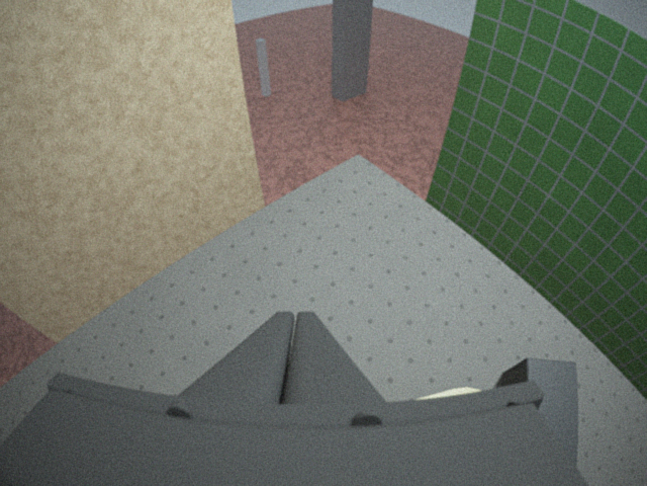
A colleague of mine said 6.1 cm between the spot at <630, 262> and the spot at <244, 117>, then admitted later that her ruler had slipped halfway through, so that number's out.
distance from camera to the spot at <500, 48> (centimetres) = 32.3
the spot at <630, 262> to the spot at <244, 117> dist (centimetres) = 65.2
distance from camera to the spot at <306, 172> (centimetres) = 174.1
